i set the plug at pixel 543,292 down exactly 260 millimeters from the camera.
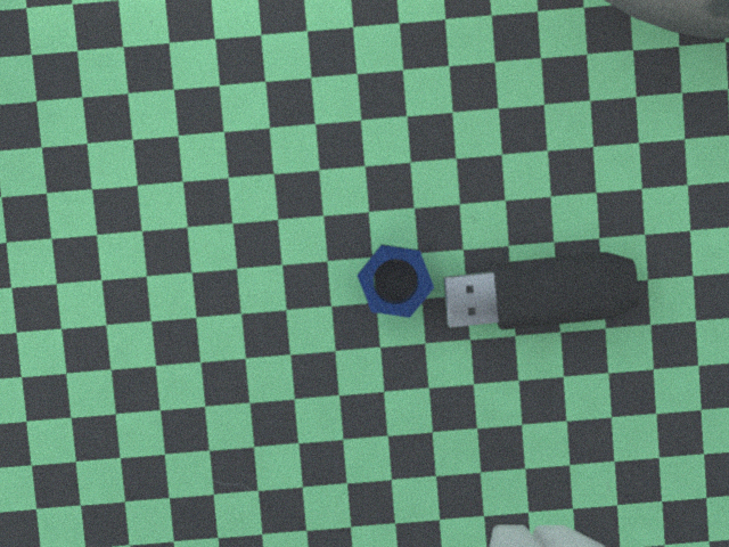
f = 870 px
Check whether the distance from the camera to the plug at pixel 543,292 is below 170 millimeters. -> No
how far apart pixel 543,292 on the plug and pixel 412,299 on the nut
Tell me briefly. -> Straight line: 39 millimeters.
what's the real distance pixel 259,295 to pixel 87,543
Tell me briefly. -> It comes to 97 millimeters.
